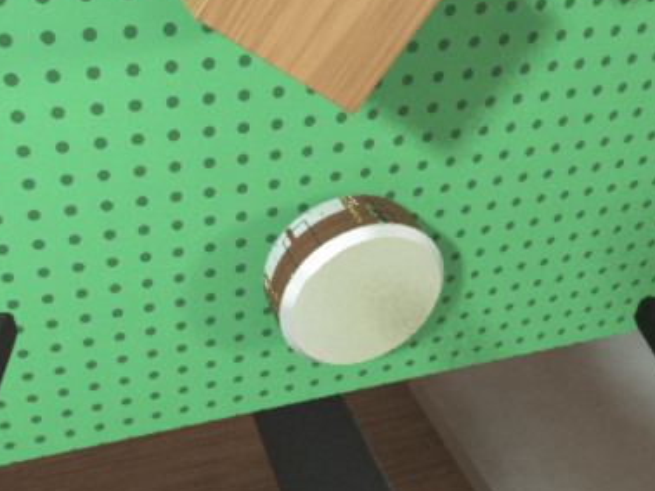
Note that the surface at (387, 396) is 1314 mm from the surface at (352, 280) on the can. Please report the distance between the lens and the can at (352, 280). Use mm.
249 mm
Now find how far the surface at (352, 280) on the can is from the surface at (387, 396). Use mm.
1314 mm
